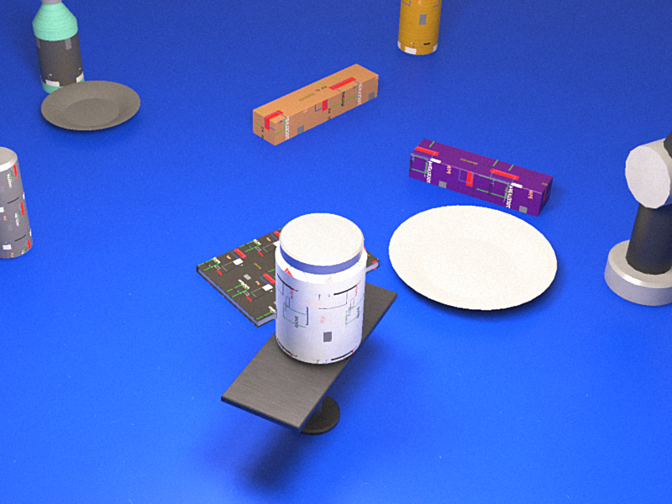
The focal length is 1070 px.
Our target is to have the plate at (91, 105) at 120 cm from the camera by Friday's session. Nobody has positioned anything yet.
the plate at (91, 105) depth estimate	159 cm
